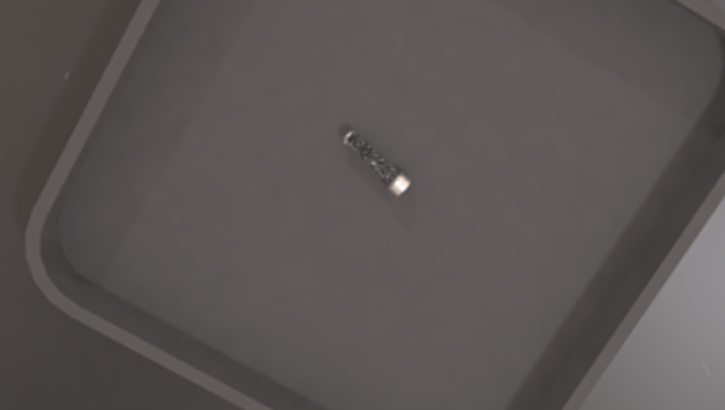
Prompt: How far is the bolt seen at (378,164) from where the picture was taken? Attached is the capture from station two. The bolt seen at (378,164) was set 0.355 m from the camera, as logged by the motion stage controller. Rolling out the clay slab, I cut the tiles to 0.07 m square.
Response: 0.355 m.

